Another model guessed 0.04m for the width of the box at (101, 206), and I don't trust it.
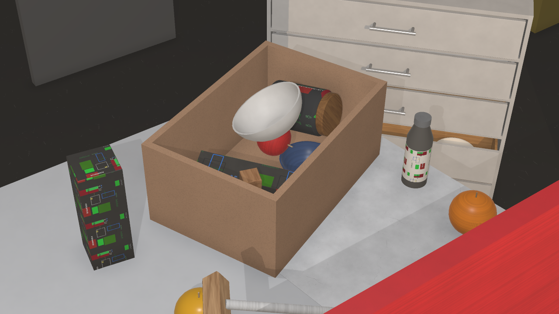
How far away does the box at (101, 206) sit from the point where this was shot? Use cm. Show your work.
Real size ≈ 8.1 cm
Opposite edges: (77, 212), (126, 202)
Apparent size = √((126 − 77)² + (212 − 202)²) = 50 px
Focal length ≈ 860 px
Distance = focal length × real size ÷ apparent size = 860 × 8.1 ÷ 50 = 139.3 cm
